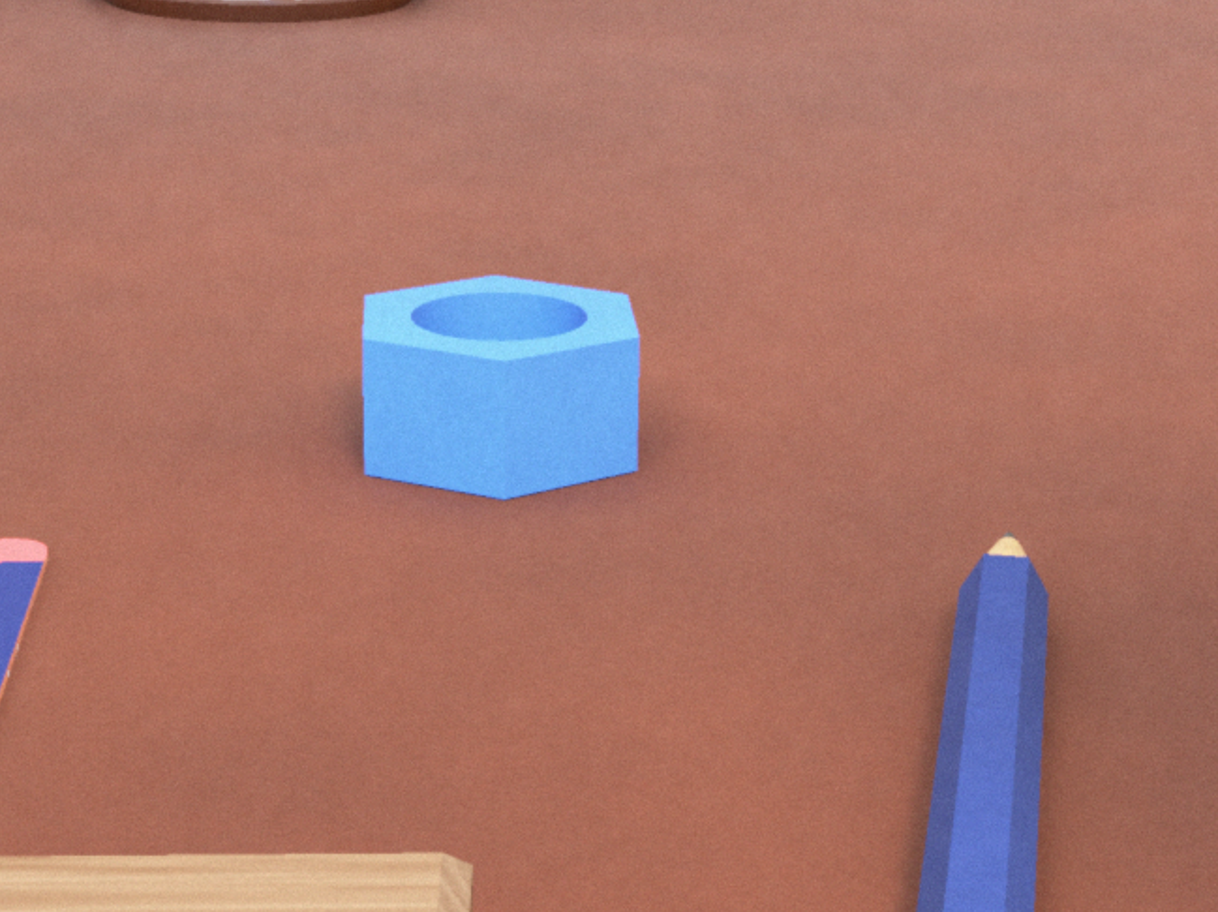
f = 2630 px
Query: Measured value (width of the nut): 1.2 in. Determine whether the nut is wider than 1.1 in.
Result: yes
